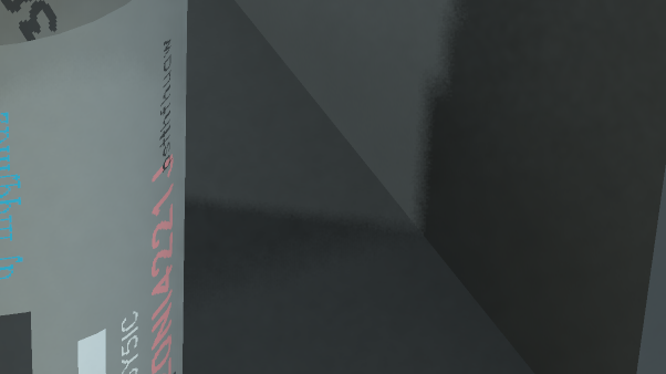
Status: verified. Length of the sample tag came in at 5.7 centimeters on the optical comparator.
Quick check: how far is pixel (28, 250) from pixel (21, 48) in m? 0.038 m
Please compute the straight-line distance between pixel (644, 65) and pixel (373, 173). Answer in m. 0.115 m
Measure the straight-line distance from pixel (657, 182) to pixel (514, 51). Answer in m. 0.044 m
